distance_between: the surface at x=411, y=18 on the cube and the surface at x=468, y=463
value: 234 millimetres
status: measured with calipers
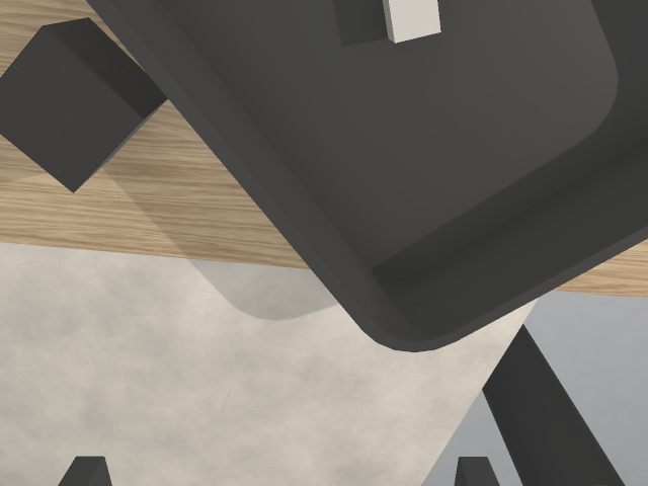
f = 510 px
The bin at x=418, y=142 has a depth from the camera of 334 millimetres.
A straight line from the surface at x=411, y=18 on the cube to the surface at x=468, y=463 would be 234 millimetres long.
